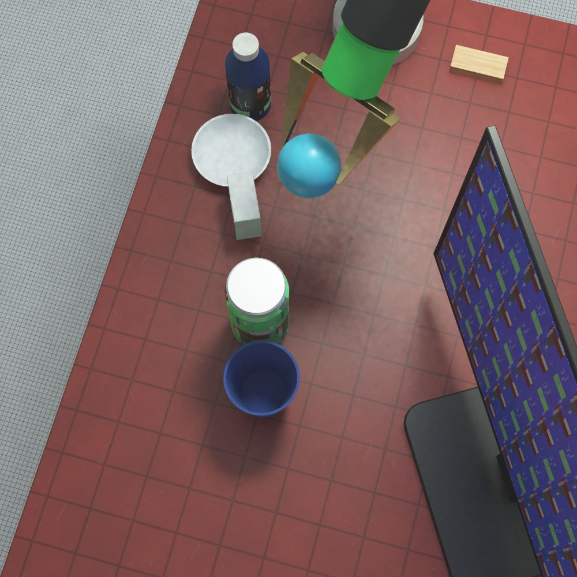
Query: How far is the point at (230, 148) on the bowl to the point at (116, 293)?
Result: 23.4cm
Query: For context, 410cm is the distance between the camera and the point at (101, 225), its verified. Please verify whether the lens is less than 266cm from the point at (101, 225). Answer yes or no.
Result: no
